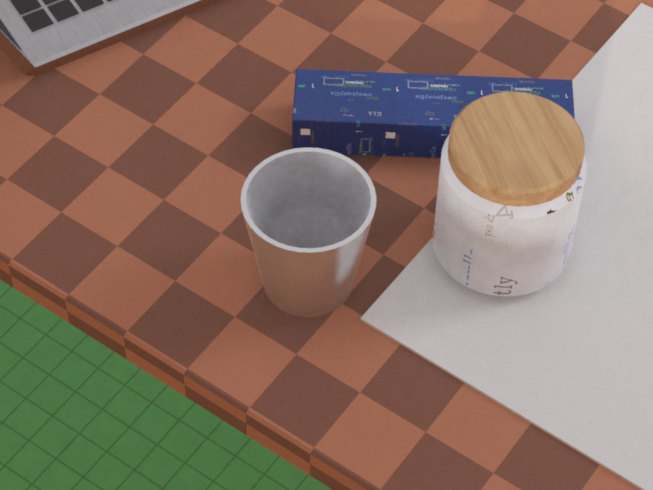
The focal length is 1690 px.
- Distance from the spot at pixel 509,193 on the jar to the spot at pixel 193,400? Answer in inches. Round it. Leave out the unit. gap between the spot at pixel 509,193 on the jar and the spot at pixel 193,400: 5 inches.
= 5
